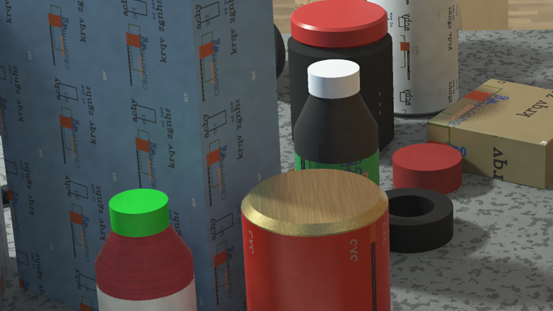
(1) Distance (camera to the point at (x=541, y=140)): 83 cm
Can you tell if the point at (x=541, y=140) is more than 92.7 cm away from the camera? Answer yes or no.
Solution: No
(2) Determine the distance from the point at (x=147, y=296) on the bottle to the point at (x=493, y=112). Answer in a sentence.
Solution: It comes to 29.2 cm.
